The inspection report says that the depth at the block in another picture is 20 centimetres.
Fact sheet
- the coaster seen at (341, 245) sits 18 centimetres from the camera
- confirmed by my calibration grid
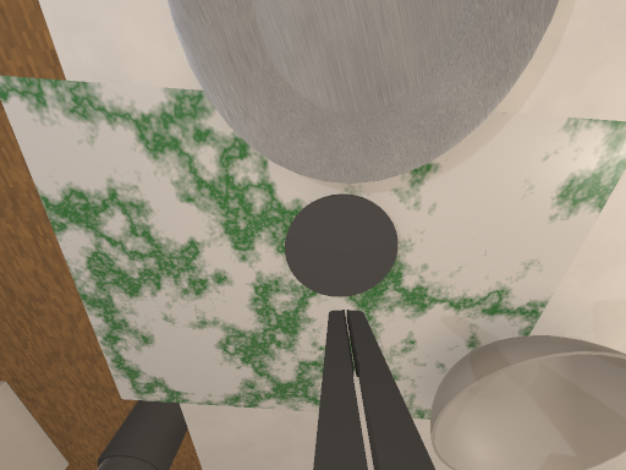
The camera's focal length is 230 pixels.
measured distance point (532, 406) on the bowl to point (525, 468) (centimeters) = 5.7
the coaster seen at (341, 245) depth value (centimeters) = 18
